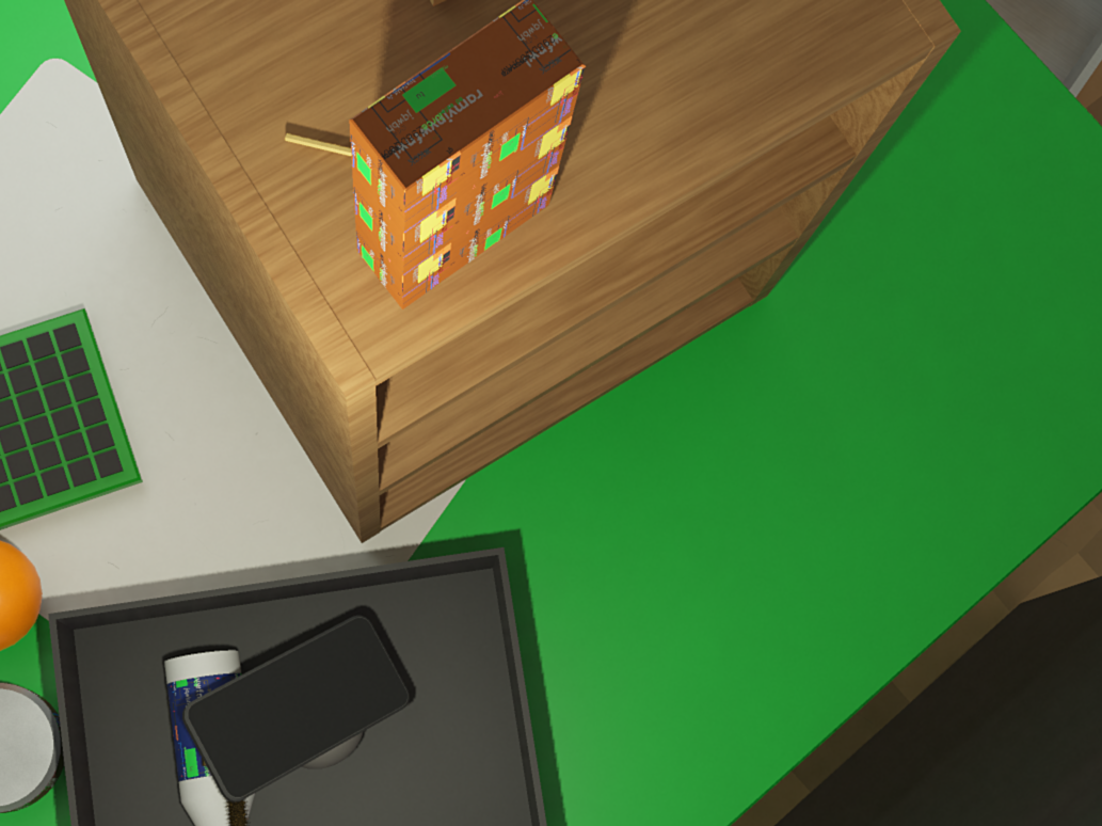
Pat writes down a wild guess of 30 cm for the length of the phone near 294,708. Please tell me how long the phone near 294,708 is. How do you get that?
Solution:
Depth: about 123.1 cm
Opposite edges: (203, 758), (390, 657)
Apparent size = sqrt((390 - 203)^2 + (758 - 657)^2) = 213 px
Focal length: about 1910 px
True size = depth * apparent size / focal length = 123.1 * 213 / 1910 = 13.7 cm
